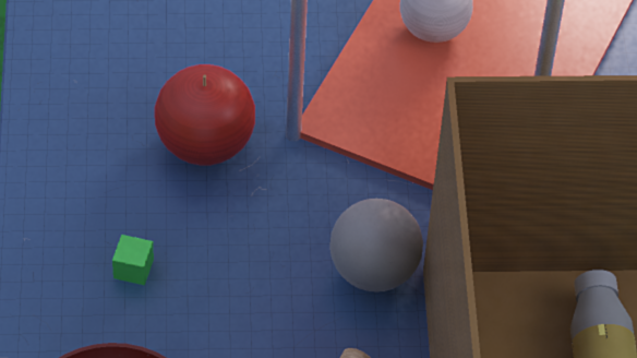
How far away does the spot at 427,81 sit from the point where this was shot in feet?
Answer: approx. 5.8 ft
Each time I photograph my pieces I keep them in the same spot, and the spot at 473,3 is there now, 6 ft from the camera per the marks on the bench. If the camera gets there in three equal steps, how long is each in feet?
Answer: 2 ft
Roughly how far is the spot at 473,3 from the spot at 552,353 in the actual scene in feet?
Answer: approx. 1.1 ft
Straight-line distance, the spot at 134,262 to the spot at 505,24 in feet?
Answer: approx. 1.2 ft
